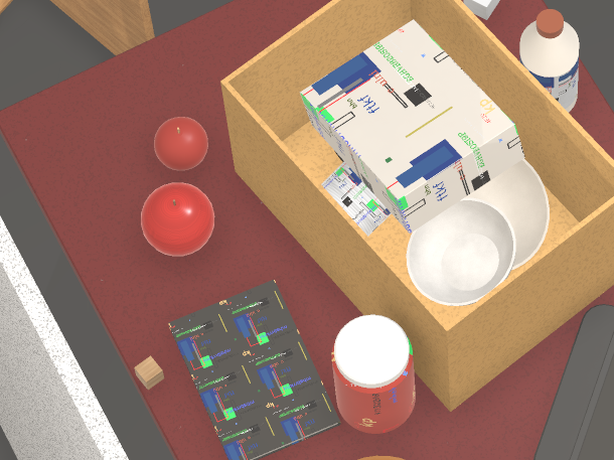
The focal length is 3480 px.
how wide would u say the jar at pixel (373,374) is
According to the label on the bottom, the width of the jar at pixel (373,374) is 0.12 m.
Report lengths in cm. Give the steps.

Physical size = 12.0 cm (from the question)
Answer: 12.0 cm
